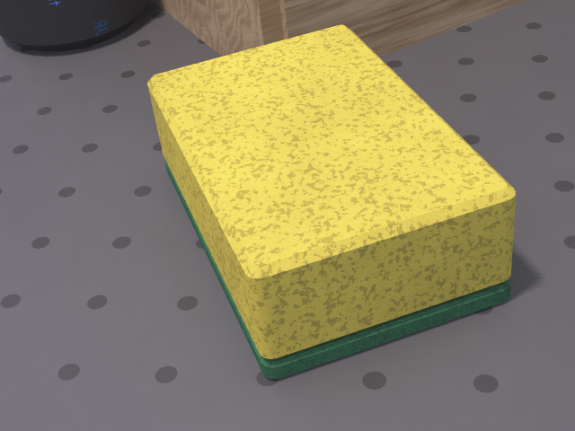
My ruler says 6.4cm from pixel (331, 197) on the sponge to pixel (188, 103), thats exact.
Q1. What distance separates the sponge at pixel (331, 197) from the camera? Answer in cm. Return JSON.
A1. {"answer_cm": 21.8}

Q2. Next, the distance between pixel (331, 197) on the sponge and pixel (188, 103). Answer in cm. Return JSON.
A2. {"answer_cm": 6.4}

